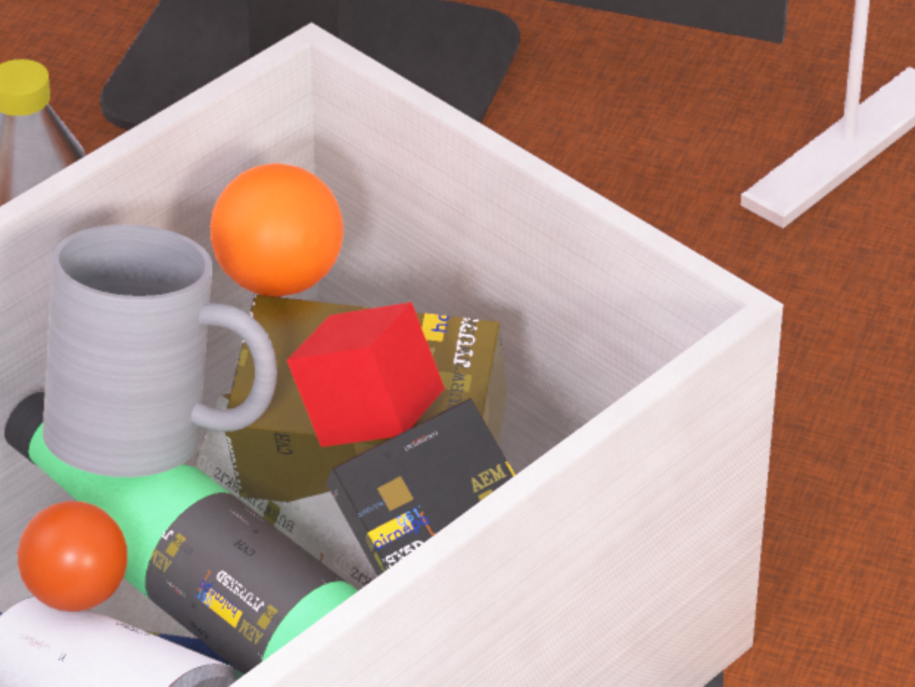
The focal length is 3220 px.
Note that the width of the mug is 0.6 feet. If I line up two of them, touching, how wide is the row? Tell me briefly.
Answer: That comes to 1.2 feet.
